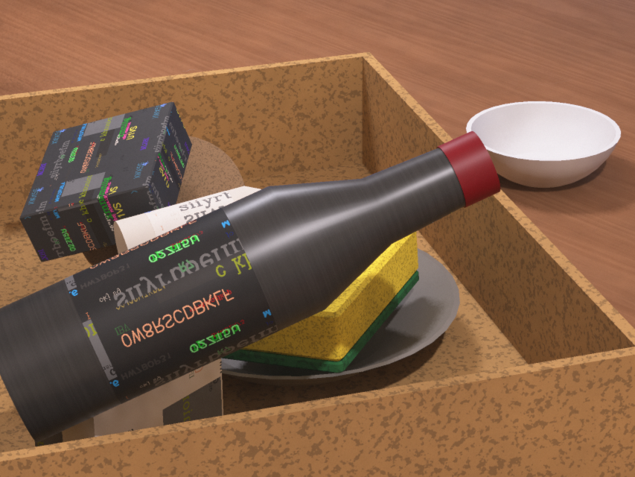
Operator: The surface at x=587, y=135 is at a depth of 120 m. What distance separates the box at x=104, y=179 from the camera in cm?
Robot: 96.7cm.
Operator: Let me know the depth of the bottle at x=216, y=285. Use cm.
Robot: 80.3cm.
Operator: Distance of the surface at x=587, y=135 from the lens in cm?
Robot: Roughly 120.9cm. The 120 m figure must have the wrong number or unit.
